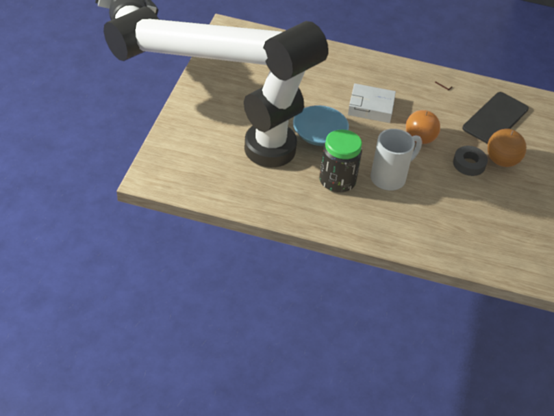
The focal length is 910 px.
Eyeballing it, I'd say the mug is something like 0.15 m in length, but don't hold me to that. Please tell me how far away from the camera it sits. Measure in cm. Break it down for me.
Real span ≈ 11.6 cm
Edge pixels: (381, 188), (403, 131)
Apparent span = √((403 − 381)² + (188 − 131)²) = 61 px
Distance from the camera = focal length × real span / apparent span = 910 × 11.6 / 61 = 173.0 cm
